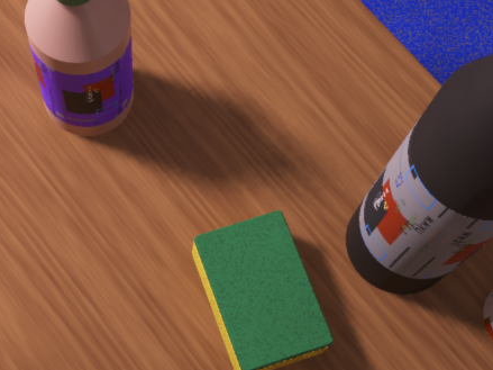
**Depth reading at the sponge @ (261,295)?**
Estimated at 537 mm.

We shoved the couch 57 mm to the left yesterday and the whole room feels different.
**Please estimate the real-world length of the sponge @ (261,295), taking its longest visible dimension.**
Somewhere around 100 mm.

